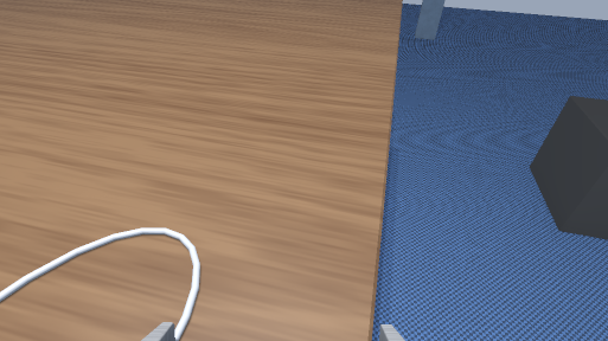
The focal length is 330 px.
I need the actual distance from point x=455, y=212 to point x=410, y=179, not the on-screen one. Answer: 221 millimetres
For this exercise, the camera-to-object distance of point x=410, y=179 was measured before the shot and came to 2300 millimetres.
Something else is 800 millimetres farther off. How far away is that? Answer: 3100 millimetres
